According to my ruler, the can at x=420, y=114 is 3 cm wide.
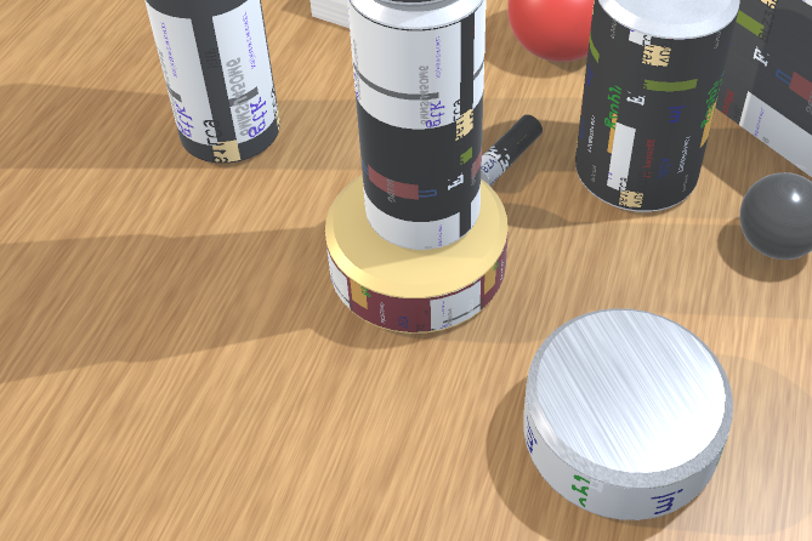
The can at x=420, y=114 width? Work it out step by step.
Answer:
Physical size = 3.0 cm (from the question)
So the width is 3.0 cm.
